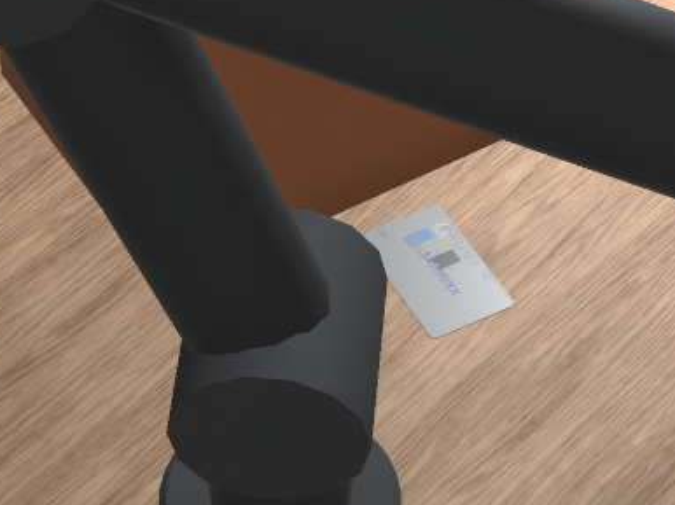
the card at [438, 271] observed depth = 1366 millimeters.
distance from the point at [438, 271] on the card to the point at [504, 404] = 99 millimeters.
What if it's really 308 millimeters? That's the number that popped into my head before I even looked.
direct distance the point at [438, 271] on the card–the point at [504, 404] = 99 millimeters.
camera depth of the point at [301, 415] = 1087 millimeters.
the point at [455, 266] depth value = 1369 millimeters.
